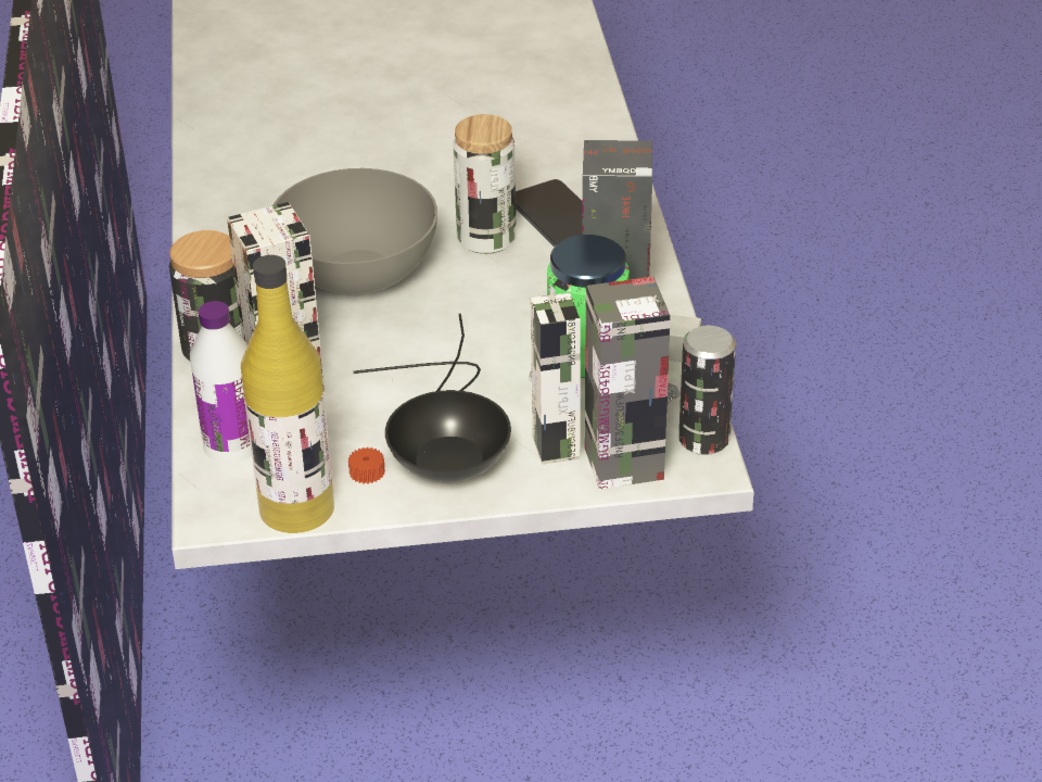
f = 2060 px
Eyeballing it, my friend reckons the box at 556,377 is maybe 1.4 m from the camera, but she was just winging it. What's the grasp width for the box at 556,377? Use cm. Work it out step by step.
Distance from the camera: about 205.8 cm
Opposite edges: (532, 378), (580, 378)
Span in pixels = 580 - 532 = 48 px
Real span = distance from the camera * span in pixels / focal length = 205.8 * 48 / 2060 = 4.8 cm
